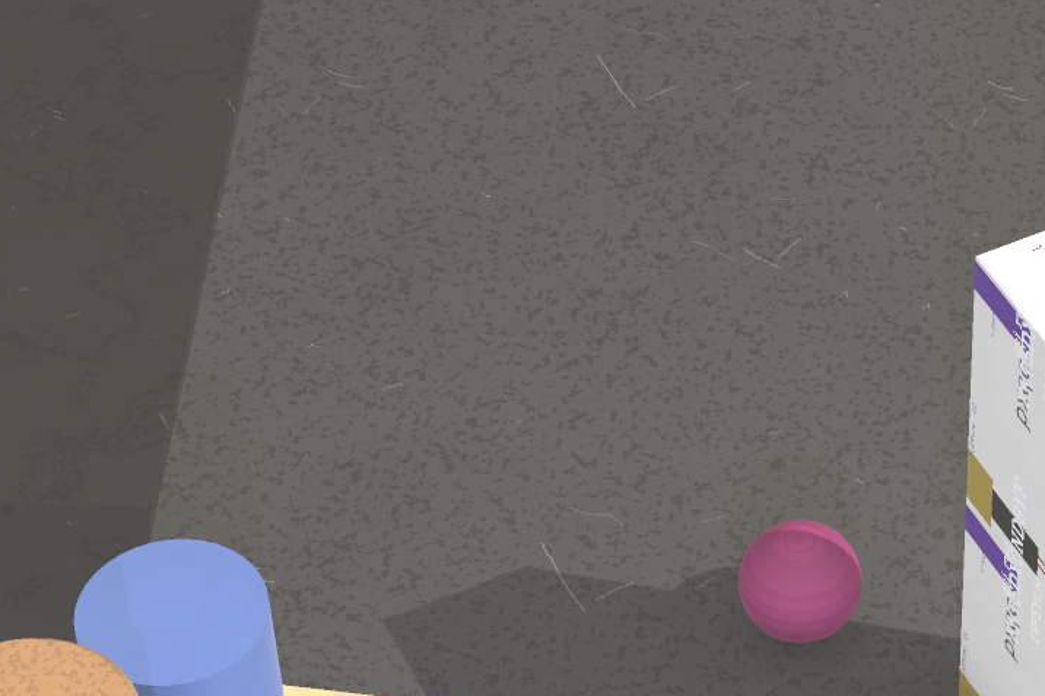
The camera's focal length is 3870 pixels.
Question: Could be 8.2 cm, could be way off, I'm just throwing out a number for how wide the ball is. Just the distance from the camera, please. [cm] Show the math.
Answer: Physical span ≈ 3.6 cm
Endpoints: (739, 581), (860, 581)
Span in the image = 860 - 739 = 121 px
Distance from the camera = focal length · physical span / span in the image = 3870 · 3.6 / 121 = 115.1 cm
